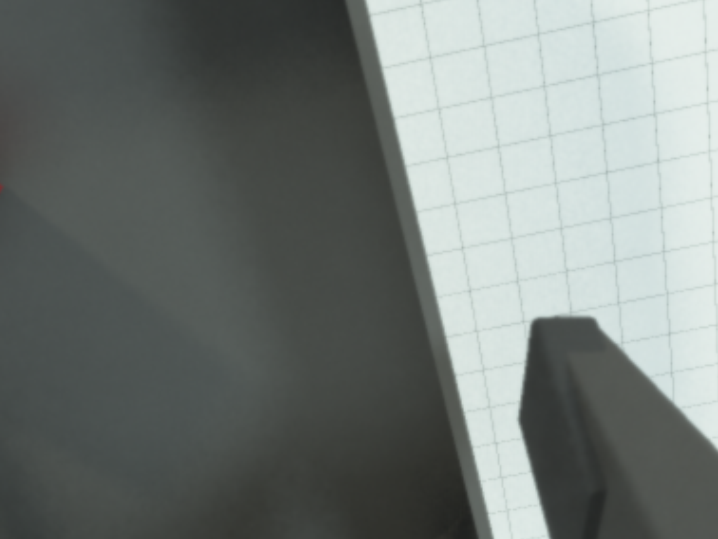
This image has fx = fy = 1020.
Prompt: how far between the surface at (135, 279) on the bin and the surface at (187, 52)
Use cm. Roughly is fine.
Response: About 5 centimetres

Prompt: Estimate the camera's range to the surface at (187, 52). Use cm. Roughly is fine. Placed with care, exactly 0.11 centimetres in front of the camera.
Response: I think there's been a mix-up: it looks like 17 centimetres, not 0.11 centimetres.

